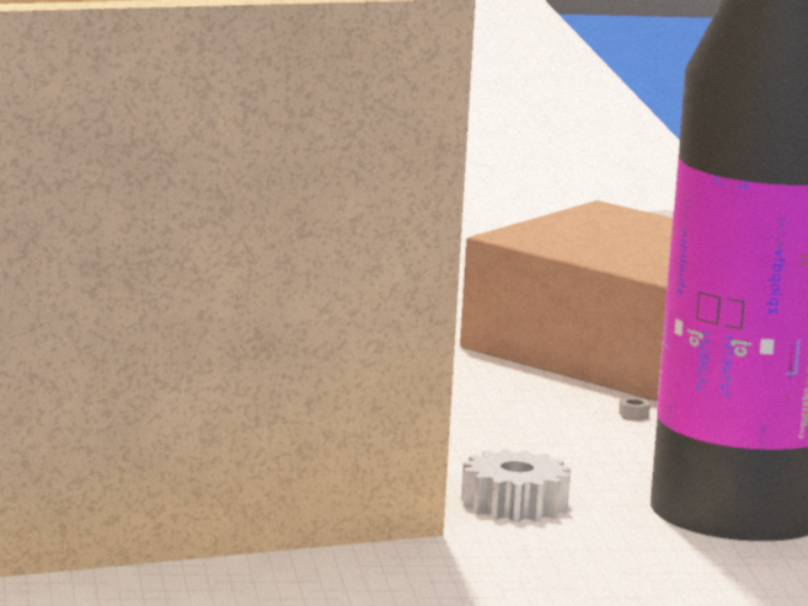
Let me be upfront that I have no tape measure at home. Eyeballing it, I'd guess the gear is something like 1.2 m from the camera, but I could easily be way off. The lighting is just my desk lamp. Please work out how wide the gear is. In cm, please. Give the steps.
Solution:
Depth ≈ 131.7 cm
Edge pixels: (461, 481), (568, 489)
Apparent span = sqrt((568 - 461)^2 + (489 - 481)^2) = 107 px
Focal length ≈ 3180 px
True span = depth * apparent span / focal length = 131.7 * 107 / 3180 = 4.4 cm
